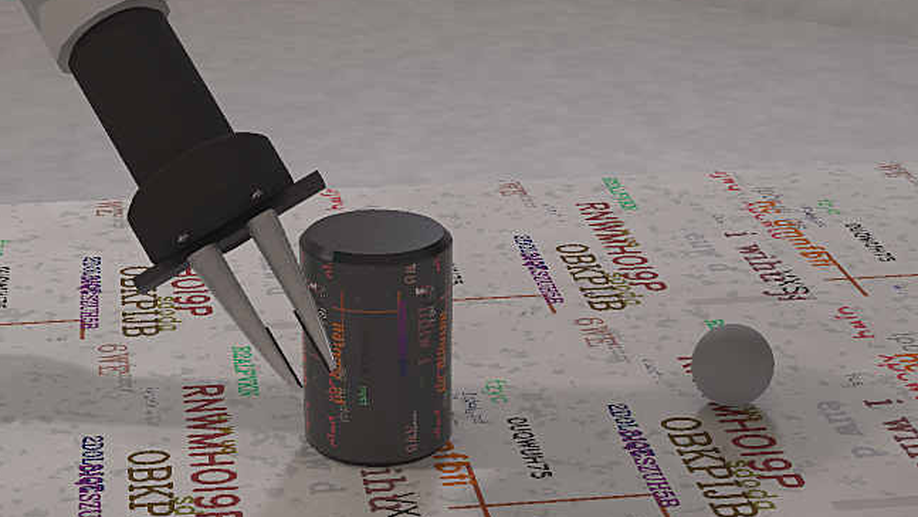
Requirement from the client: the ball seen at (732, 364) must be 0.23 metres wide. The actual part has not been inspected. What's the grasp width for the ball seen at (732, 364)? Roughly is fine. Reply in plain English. About 0.04 metres.
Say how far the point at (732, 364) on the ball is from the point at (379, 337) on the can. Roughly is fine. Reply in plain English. Looks like 0.19 metres.
